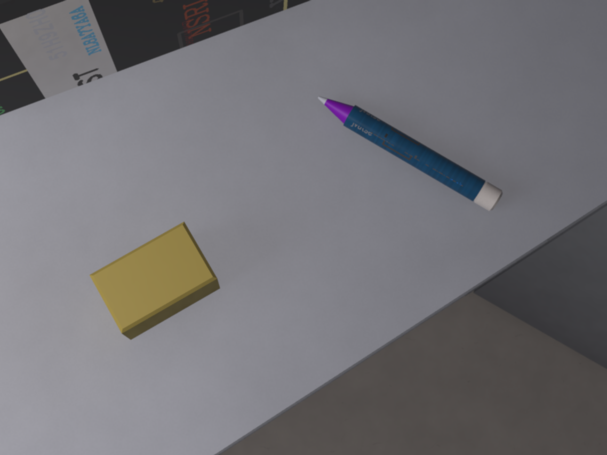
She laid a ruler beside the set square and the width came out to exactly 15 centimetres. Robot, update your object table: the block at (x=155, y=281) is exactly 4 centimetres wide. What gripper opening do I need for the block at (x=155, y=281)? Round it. 4 centimetres.
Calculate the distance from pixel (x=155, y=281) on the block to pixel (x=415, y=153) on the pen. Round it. Approximately 12 centimetres.
